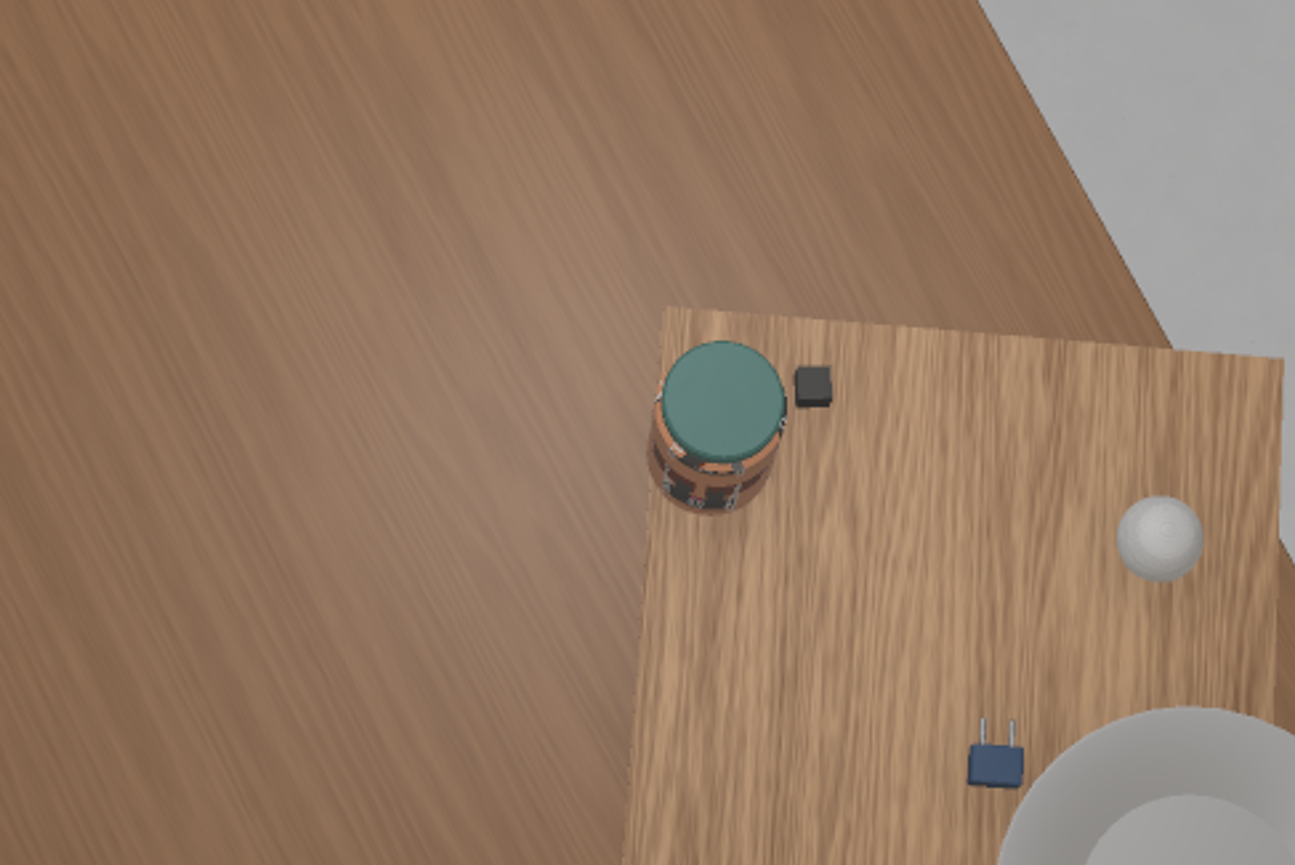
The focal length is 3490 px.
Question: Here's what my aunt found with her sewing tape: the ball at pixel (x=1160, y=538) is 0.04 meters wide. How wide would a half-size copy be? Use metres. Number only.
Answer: 0.02

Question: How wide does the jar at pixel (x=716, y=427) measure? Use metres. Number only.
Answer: 0.06

